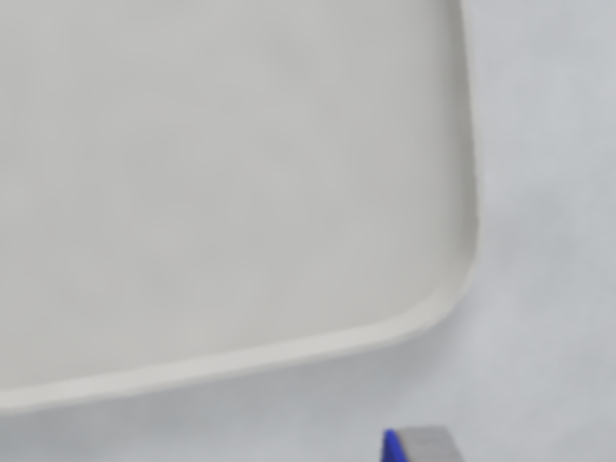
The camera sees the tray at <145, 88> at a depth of 13.1 inches.
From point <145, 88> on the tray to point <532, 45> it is 6.6 inches.
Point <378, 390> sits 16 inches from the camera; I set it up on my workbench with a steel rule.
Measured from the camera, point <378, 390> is 16 inches away.
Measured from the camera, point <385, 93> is 14 inches away.
